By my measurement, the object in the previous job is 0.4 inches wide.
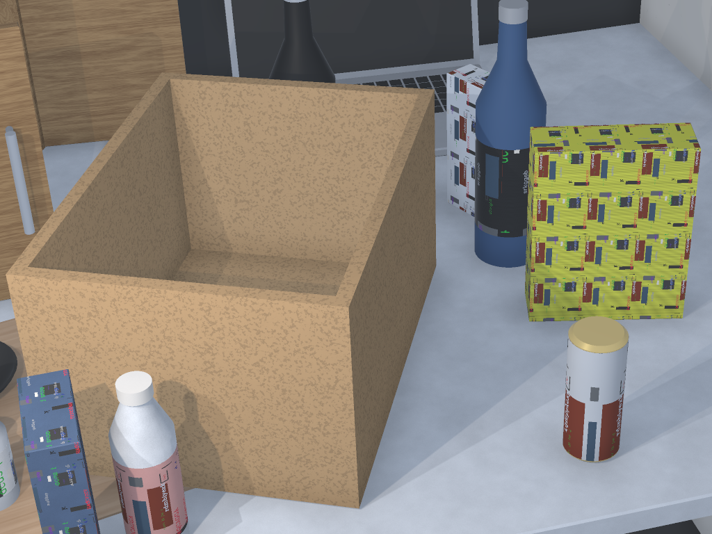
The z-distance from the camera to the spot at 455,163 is 64.7 inches.
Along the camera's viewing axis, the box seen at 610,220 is 55.1 inches out.
